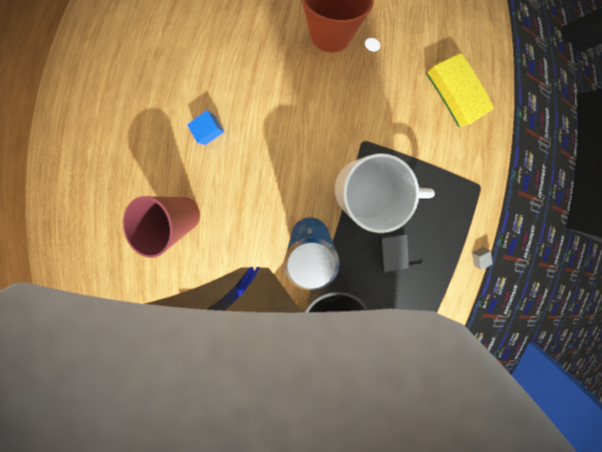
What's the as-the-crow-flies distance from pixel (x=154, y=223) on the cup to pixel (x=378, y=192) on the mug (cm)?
31.7
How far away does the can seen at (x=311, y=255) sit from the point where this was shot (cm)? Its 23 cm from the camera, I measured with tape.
23
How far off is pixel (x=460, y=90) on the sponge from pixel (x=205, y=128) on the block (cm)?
33.9
